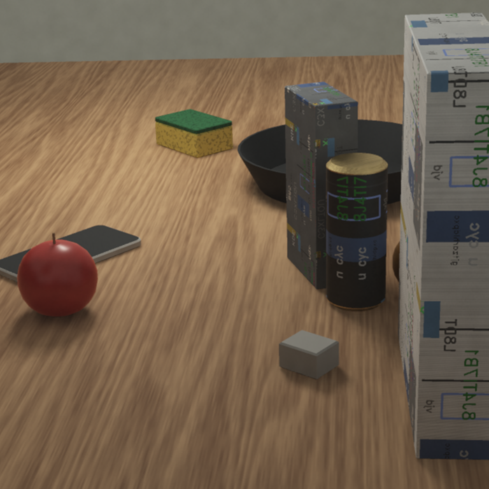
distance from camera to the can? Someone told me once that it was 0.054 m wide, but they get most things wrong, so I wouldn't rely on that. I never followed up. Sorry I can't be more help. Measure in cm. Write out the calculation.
Physical size: about 5.2 cm
Opposite edges: (326, 232), (386, 232)
Size in pixels = 386 - 326 = 60 px
Focal length: about 1150 px
Distance = focal length * physical size / size in pixels = 1150 * 5.2 / 60 = 99.7 cm
